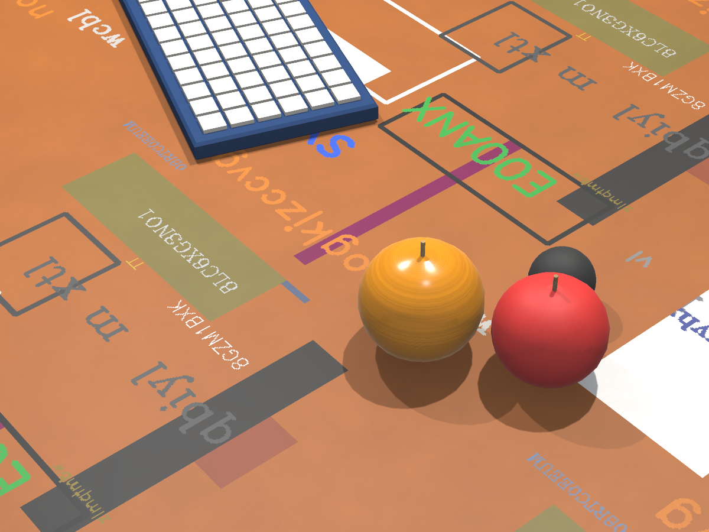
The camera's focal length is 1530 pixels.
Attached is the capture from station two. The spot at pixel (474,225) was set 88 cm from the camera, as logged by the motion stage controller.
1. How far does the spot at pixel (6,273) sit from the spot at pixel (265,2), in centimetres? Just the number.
28.9
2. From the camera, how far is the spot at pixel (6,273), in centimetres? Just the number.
85.1
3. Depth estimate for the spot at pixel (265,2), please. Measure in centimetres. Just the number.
103.2
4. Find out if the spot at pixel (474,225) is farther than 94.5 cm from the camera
No.
